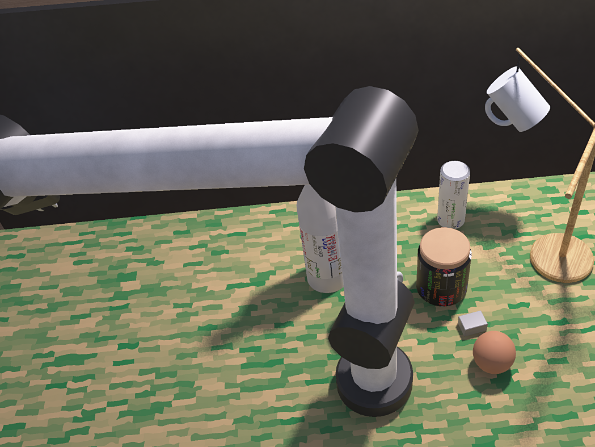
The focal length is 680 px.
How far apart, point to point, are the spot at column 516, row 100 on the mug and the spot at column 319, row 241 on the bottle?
398 millimeters
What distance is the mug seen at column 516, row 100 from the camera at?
1114 millimeters
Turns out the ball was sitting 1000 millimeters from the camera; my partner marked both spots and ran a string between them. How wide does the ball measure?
63 millimeters
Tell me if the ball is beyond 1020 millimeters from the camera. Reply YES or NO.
NO
